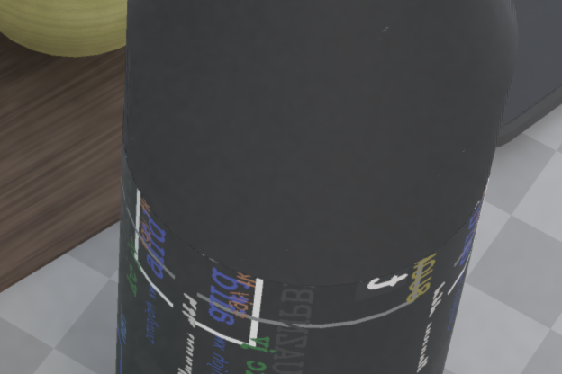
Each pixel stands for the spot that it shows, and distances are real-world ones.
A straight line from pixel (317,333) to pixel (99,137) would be 0.199 meters long.
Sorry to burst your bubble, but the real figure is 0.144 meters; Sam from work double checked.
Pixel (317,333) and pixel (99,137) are 0.144 meters apart.
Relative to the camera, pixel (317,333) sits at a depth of 0.37 meters.
